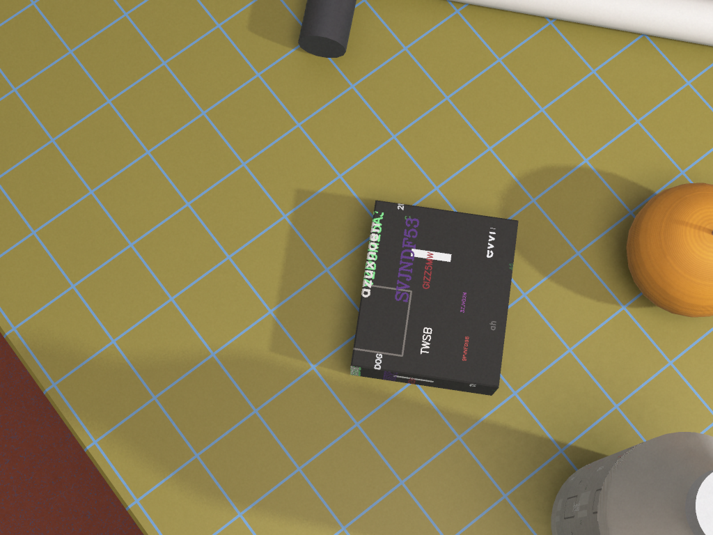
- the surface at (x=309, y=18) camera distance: 0.636 m.
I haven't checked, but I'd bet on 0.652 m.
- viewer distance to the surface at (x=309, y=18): 0.636 m.
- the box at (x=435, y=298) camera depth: 0.59 m.
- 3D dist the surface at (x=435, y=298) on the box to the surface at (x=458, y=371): 0.039 m.
